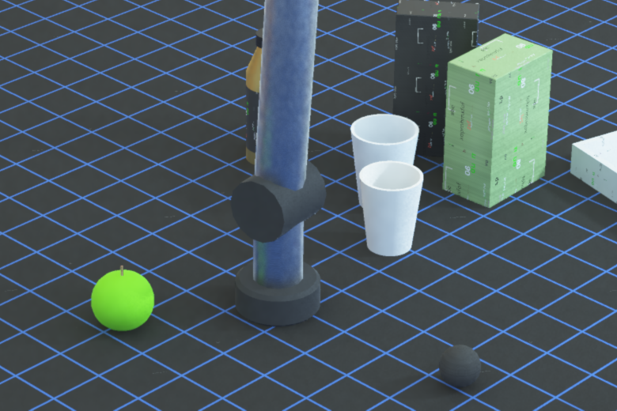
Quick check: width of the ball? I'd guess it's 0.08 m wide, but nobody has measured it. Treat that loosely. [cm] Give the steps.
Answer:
Distance from the camera ≈ 225.5 cm
Edge pixels: (439, 365), (480, 365)
Span in pixels = 480 - 439 = 41 px
Focal length ≈ 2400 px
Physical span = distance from the camera * span in pixels / focal length = 225.5 * 41 / 2400 = 3.9 cm
